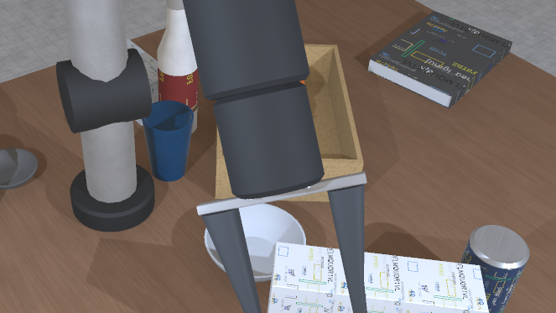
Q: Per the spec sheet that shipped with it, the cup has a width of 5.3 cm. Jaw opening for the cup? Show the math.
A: Physical size = 5.3 cm (from the question)
So the width is 5.3 cm.
